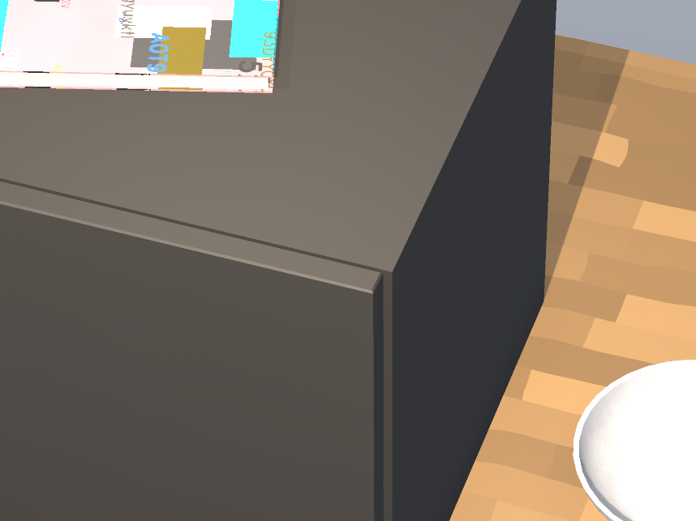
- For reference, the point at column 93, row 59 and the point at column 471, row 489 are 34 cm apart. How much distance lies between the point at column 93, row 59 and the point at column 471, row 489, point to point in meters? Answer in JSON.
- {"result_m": 0.34}
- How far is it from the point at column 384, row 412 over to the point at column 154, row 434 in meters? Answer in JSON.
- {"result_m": 0.12}
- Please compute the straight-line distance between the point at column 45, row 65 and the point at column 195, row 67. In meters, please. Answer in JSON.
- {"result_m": 0.07}
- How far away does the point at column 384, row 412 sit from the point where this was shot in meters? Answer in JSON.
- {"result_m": 1.75}
